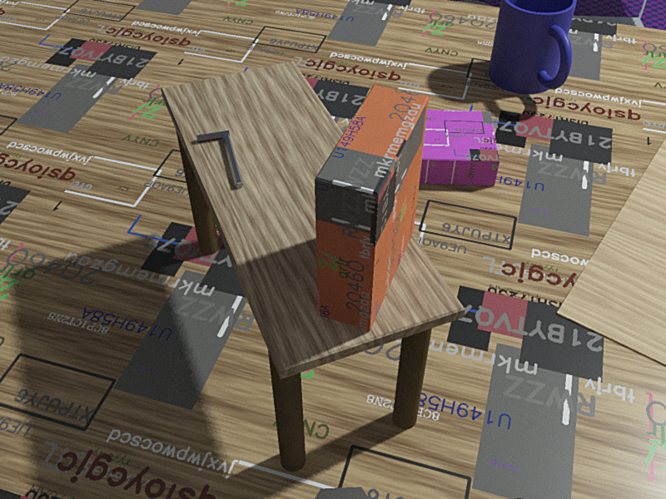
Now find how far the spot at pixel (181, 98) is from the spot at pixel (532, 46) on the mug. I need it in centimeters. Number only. 35.3
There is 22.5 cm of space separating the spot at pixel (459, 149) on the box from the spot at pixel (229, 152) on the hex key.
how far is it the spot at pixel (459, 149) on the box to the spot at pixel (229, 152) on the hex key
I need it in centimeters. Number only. 22.5
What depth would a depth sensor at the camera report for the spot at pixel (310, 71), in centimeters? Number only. 65.8
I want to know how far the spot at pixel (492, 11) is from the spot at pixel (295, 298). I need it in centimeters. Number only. 54.7
